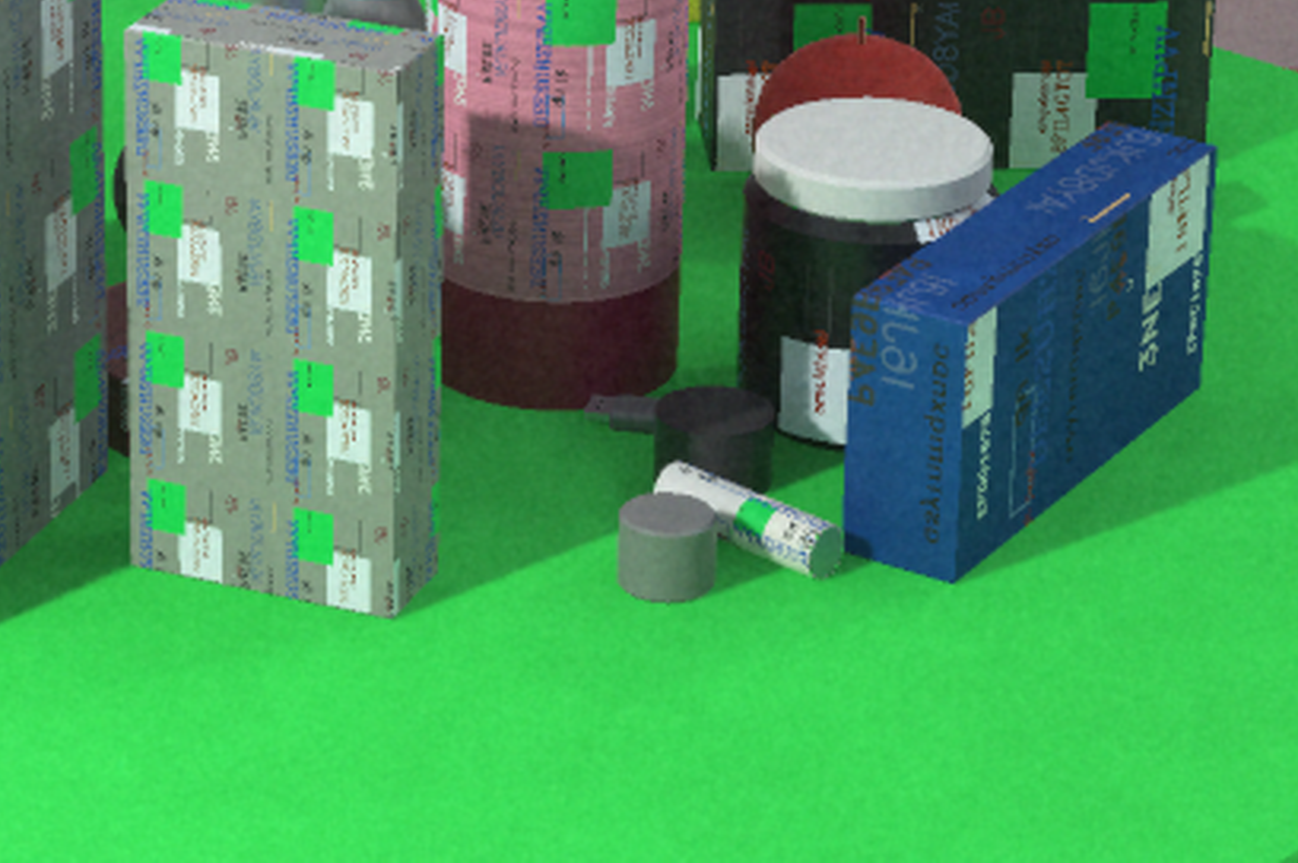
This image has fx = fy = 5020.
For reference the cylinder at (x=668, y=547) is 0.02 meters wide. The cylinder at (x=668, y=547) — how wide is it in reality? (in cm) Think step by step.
True size = 2.0 cm, as given
So the width is 2.0 cm.
